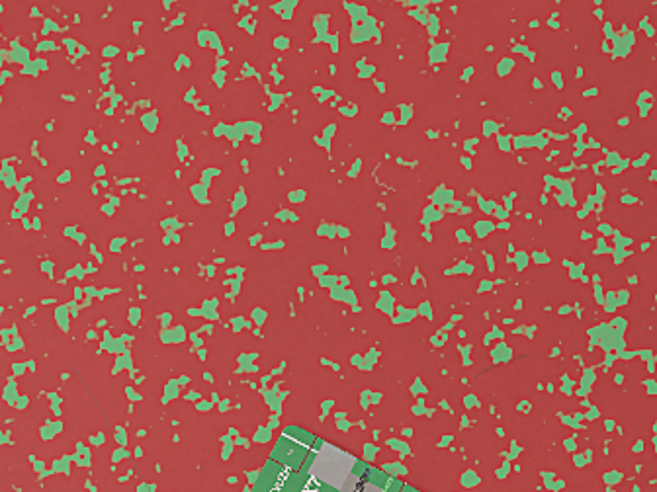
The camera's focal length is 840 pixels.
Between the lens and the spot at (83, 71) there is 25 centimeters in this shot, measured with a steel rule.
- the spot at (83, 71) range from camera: 25 centimeters
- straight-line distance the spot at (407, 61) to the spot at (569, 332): 9 centimeters
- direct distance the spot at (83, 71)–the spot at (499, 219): 13 centimeters
